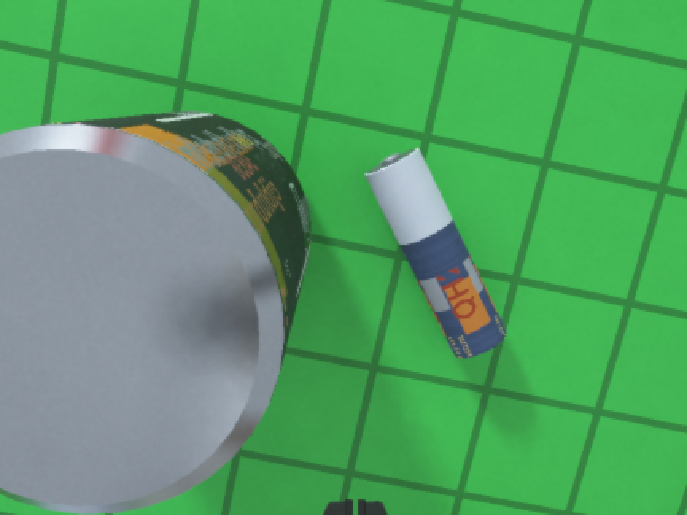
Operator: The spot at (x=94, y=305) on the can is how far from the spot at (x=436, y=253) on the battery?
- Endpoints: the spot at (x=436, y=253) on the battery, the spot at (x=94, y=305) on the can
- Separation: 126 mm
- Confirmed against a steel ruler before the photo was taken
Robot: 126 mm
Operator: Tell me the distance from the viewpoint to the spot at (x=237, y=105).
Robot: Approx. 256 mm
